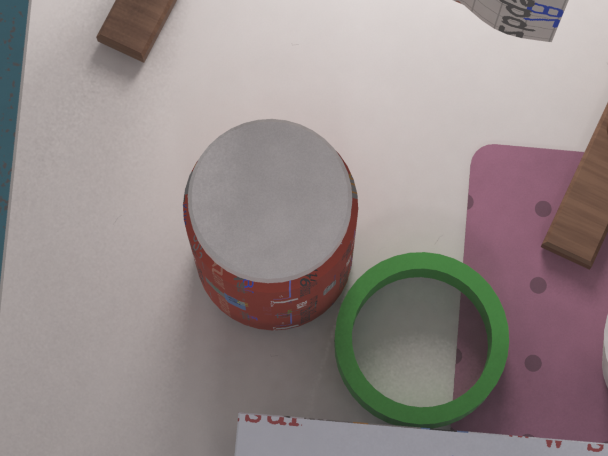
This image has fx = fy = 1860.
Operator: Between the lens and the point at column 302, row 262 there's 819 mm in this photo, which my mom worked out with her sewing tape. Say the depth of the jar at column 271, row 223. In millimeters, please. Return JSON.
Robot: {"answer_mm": 823}
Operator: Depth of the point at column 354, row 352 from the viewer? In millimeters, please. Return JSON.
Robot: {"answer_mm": 935}
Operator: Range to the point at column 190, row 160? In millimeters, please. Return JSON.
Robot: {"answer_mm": 957}
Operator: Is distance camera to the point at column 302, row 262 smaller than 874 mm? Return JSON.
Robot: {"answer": true}
